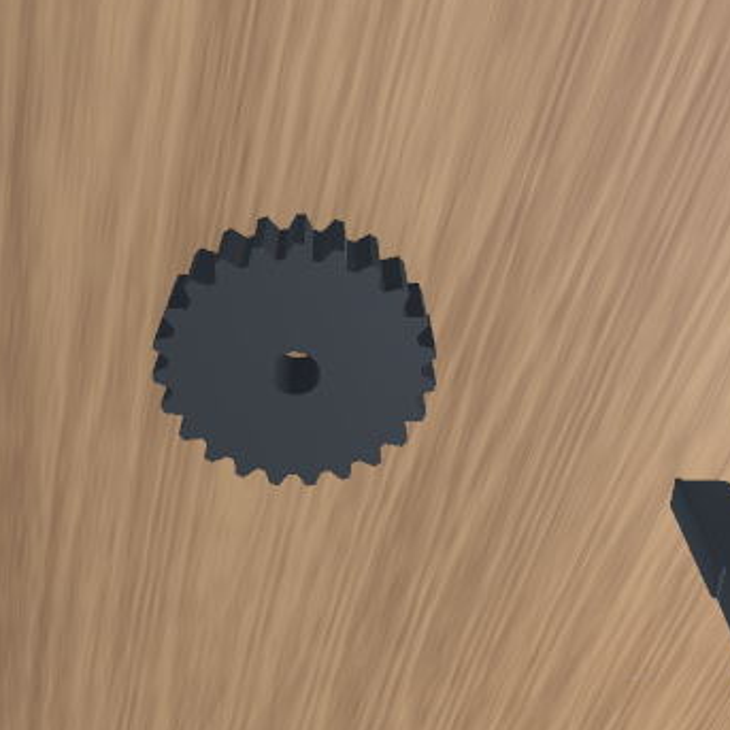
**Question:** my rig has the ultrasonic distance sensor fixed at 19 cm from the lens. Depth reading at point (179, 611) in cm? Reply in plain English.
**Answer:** Point (179, 611) sits 18 cm from the camera.

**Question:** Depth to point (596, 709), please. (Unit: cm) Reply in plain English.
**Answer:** The depth of point (596, 709) is 19 cm.

